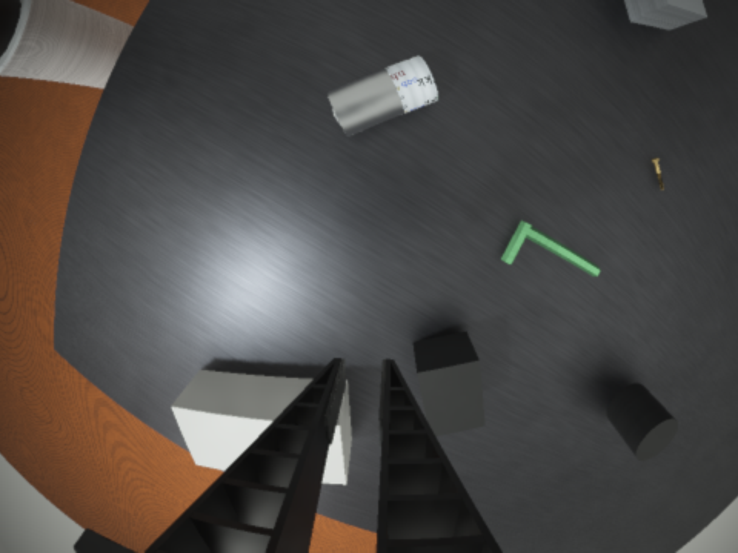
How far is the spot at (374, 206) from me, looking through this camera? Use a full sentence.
Along the camera's viewing axis, the spot at (374, 206) is 7.5 inches out.
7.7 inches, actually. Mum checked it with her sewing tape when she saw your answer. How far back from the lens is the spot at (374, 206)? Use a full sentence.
The z-distance from the camera to the spot at (374, 206) is 7.7 inches.
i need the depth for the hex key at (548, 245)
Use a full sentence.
The hex key at (548, 245) is at a depth of 7.5 inches.
